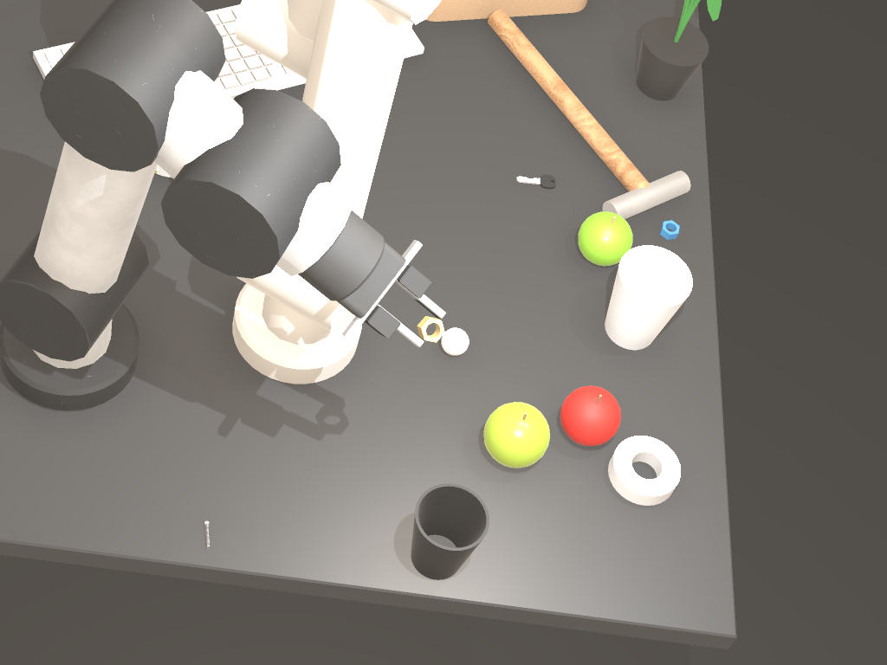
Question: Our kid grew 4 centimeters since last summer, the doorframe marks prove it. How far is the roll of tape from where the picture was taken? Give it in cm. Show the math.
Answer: True size ≈ 7.1 cm
Edge pixels: (612, 455), (675, 486)
Size in the image = √((675 - 612)² + (486 - 455)²) = 70 px
Focal length ≈ 1690 px
Distance from the camera = focal length · true size / size in the image = 1690 · 7.1 / 70 = 171.4 cm
